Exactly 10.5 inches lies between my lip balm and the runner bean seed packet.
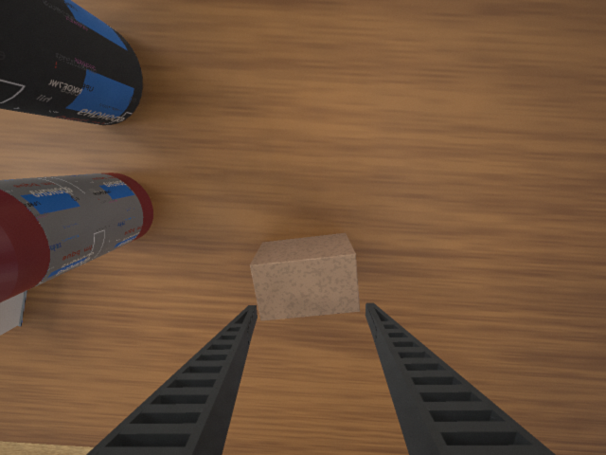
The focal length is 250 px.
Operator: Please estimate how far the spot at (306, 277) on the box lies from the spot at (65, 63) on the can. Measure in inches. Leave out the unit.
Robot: 7.5
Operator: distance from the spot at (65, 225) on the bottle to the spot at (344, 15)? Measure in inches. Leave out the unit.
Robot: 9.3
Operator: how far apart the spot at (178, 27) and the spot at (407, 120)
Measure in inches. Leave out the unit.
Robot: 7.6
